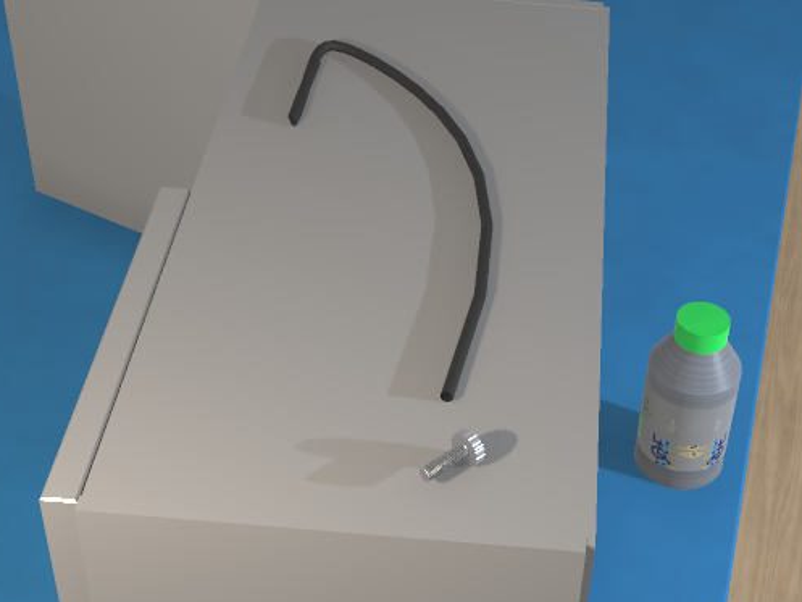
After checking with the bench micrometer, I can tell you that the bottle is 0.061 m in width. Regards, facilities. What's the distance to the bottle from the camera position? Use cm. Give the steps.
True size = 6.1 cm (as stated)
Endpoints: (644, 387), (734, 402)
Size in pixels = √((734 - 644)² + (402 - 387)²) = 91 px
Focal length ≈ 1600 px
Distance from the camera = focal length · true size / size in pixels = 1600 · 6.1 / 91 = 107.3 cm
